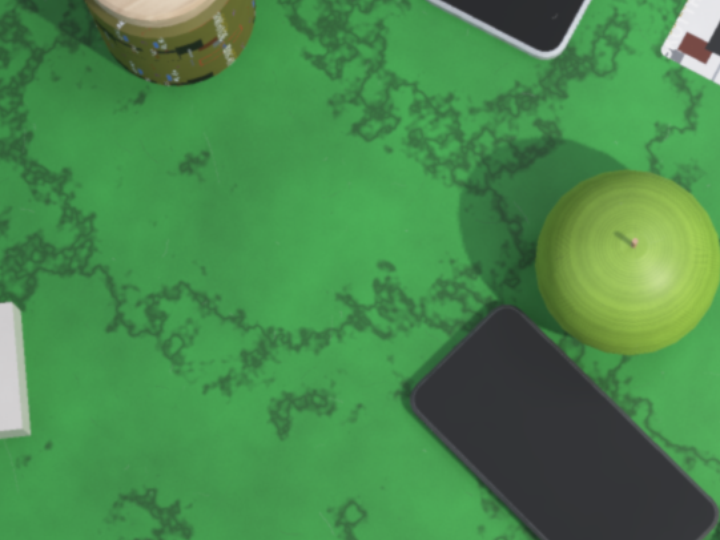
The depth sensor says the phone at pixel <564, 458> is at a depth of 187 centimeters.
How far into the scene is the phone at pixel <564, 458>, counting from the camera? 187 centimeters.
